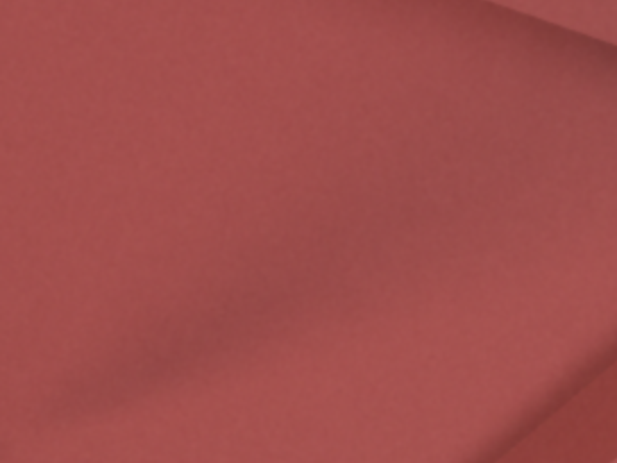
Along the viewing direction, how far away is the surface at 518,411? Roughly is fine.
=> The z-distance from the camera to the surface at 518,411 is 16 cm.
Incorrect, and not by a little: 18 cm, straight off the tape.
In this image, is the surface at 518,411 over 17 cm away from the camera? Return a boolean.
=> true
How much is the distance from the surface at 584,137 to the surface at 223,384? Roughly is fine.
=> Measured in 3D, the distance from the surface at 584,137 to the surface at 223,384 is 6 cm.
